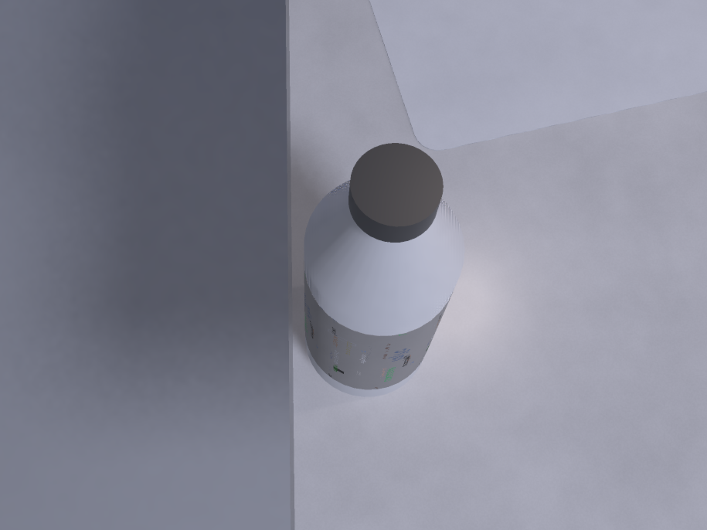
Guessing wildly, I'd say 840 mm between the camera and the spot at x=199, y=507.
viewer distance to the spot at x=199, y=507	1189 mm
